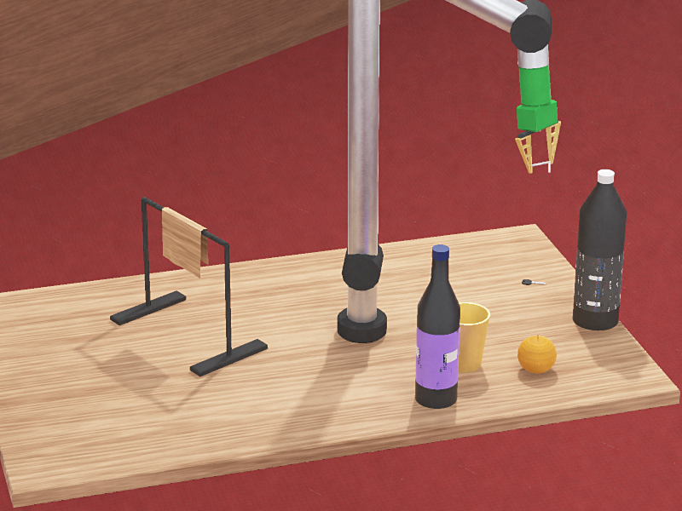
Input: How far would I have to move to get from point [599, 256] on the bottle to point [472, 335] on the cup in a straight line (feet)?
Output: Roughly 1 ft
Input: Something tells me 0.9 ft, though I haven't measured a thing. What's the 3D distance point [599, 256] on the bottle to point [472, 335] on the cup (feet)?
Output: Roughly 1 ft
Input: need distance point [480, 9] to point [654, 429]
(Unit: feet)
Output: Roughly 5.6 ft
